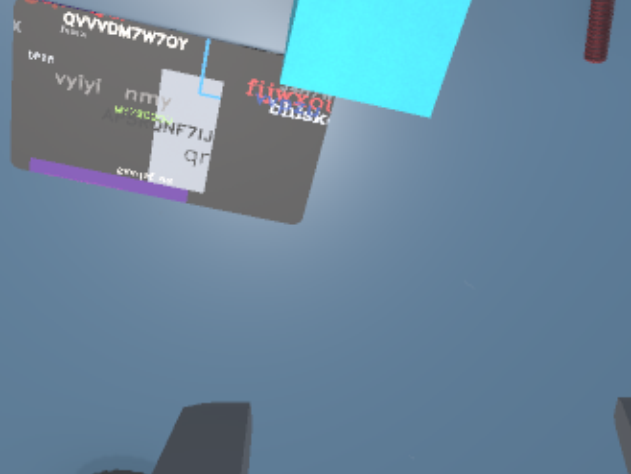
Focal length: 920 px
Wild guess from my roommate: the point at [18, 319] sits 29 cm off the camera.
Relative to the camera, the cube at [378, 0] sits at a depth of 20 cm.
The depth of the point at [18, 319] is 31 cm.
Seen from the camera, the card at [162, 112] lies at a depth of 26 cm.
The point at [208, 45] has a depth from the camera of 24 cm.
